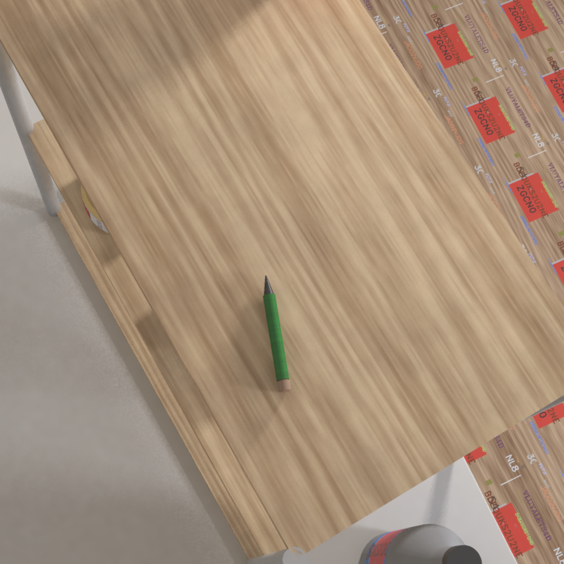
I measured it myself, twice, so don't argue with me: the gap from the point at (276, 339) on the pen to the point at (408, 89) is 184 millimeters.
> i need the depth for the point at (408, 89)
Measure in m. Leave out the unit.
0.623
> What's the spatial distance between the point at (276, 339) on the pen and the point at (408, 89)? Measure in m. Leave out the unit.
0.184
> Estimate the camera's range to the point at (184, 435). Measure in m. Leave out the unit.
0.896
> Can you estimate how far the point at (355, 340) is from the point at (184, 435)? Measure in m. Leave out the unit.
0.363
